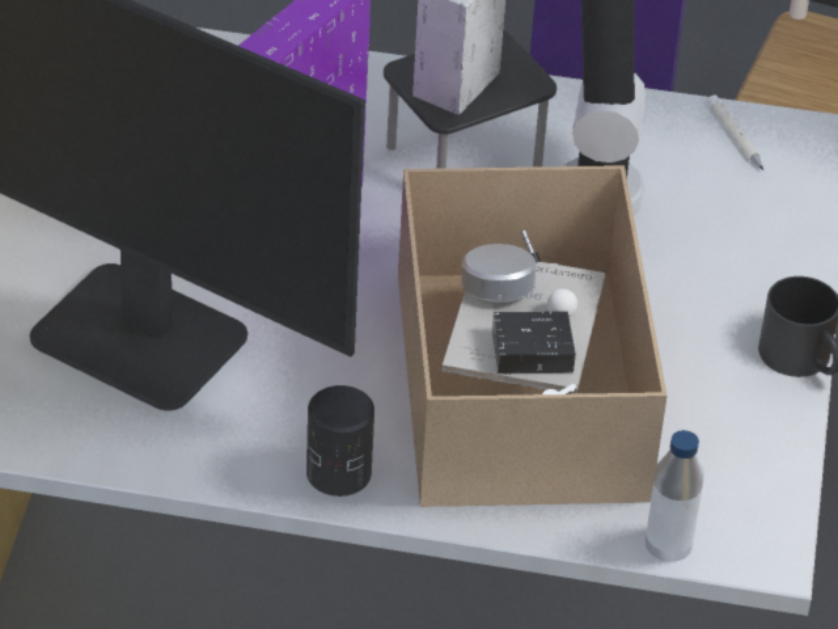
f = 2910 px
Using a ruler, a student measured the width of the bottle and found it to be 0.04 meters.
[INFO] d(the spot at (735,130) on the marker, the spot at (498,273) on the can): 0.43 meters
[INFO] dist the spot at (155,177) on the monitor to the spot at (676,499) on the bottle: 0.52 meters
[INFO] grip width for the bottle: 0.04 meters
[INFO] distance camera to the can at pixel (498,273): 2.55 meters
